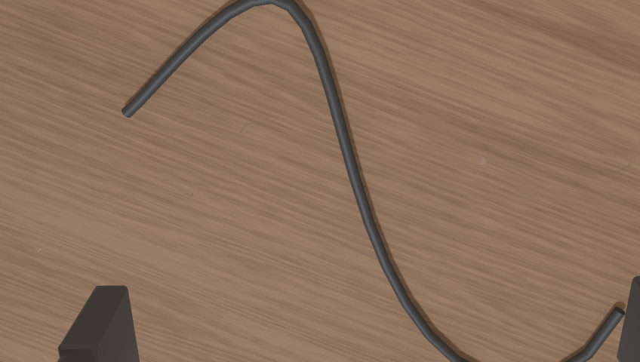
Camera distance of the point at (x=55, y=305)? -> 25.6 centimetres
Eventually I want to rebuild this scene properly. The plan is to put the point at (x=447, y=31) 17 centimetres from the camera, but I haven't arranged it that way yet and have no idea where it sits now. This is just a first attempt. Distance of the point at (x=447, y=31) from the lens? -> 18.2 centimetres
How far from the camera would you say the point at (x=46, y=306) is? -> 25.7 centimetres
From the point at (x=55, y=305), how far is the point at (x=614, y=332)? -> 21.8 centimetres
